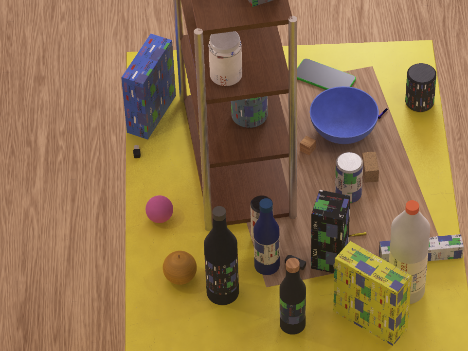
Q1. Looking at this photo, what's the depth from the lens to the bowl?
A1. About 4.8m

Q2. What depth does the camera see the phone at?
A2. About 4.89m

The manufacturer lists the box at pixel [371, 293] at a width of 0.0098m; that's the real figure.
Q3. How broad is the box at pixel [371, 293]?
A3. 0.0098m can't be right. It looks like about 0.19m.

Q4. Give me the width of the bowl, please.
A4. About 0.17m

